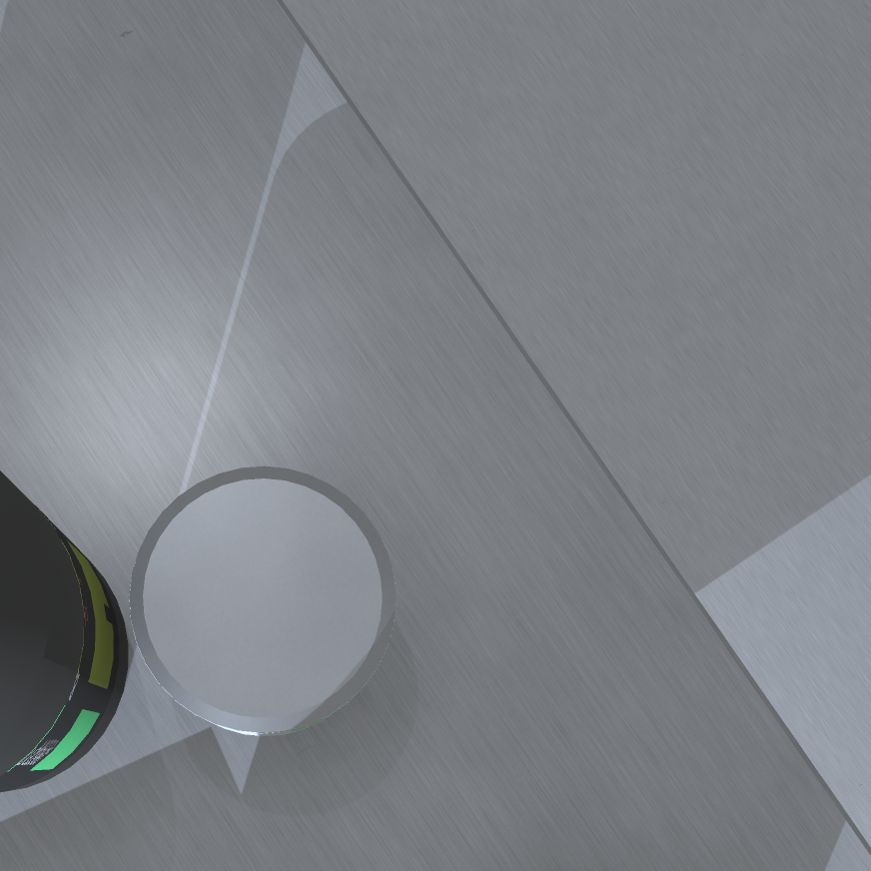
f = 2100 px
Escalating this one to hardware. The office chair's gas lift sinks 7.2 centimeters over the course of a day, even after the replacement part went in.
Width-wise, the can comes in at 7.3 centimeters.
